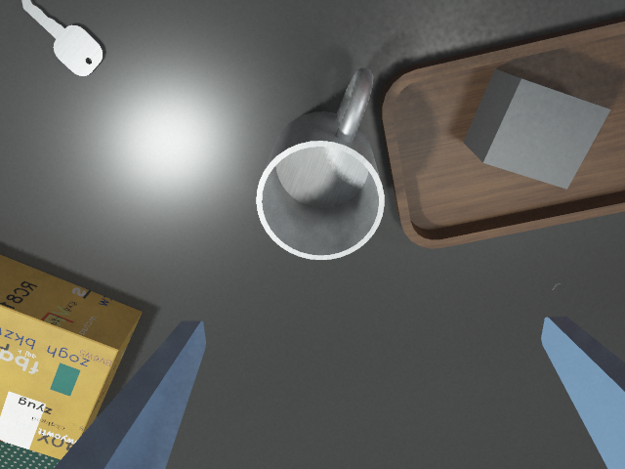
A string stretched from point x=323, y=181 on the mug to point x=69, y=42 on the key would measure 17.8 cm.
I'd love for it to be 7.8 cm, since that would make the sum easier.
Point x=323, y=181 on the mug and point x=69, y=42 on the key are 17.8 cm apart.
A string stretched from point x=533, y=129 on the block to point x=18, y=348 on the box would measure 37 cm.
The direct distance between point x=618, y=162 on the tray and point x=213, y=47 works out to 28.3 cm.
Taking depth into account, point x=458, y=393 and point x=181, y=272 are 26.1 cm apart.
